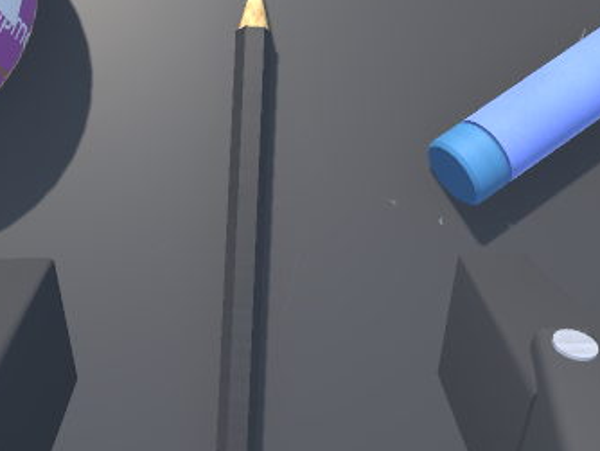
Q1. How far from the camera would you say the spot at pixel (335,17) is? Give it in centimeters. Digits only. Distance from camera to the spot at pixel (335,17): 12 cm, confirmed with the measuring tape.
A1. 12

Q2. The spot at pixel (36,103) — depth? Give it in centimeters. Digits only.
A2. 11

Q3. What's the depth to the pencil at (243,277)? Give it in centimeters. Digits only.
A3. 10.8

